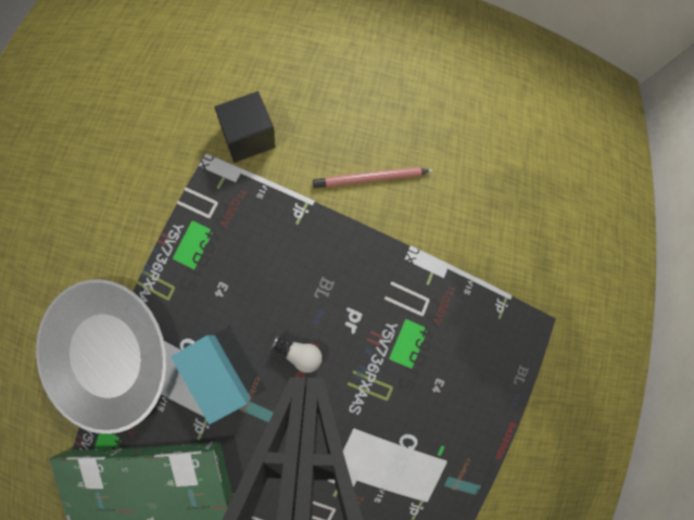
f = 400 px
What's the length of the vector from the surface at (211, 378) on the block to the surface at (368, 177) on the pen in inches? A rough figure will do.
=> 10
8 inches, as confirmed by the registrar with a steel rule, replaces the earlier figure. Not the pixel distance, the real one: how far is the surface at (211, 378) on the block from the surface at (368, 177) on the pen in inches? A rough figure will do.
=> 8
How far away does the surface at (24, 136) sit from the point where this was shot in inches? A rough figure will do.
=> 12
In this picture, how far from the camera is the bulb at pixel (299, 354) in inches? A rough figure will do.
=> 11
